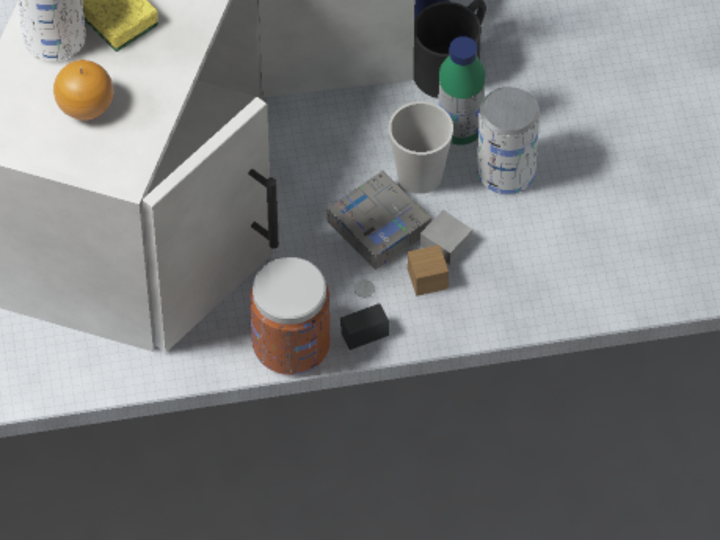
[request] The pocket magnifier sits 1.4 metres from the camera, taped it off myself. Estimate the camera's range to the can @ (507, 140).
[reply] 3.88 metres
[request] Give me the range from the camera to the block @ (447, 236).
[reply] 3.92 metres
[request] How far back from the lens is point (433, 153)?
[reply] 3.9 metres
